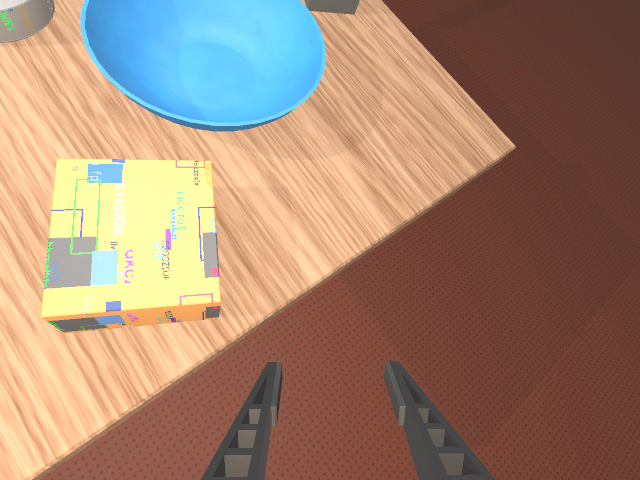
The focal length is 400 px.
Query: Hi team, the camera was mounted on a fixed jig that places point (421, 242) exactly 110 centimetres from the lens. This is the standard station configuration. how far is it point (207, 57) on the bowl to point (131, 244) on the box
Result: about 16.6 centimetres
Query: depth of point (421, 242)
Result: 110 centimetres
